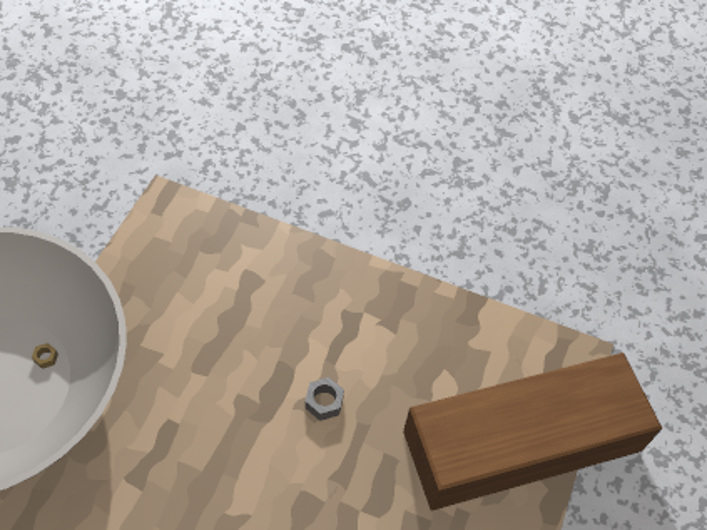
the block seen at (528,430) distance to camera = 370 millimeters
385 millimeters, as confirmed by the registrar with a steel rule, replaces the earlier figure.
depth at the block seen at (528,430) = 385 millimeters
